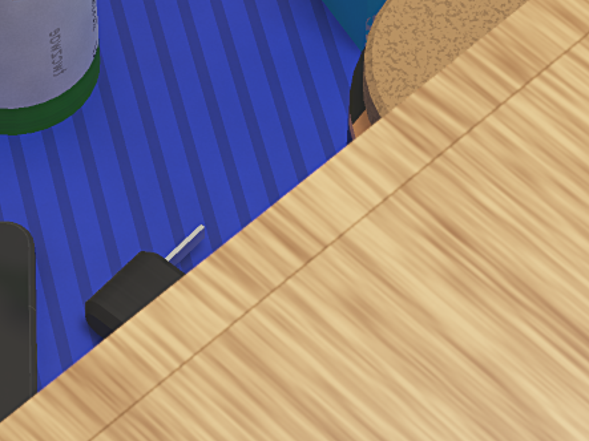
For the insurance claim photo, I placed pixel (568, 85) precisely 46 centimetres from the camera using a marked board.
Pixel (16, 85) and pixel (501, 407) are 62.8 centimetres apart.
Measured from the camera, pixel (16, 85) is 103.1 centimetres away.
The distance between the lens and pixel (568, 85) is 46 centimetres.
